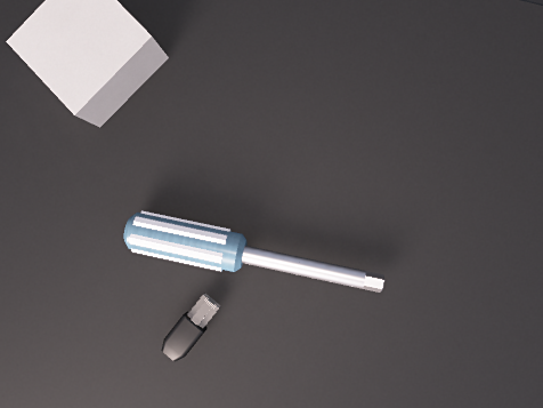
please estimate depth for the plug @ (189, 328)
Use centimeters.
26.5 centimeters

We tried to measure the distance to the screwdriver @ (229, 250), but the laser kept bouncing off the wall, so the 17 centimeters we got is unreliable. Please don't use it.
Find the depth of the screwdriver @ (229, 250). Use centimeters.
25.6 centimeters

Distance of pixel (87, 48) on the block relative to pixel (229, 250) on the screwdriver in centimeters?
13.1 centimeters

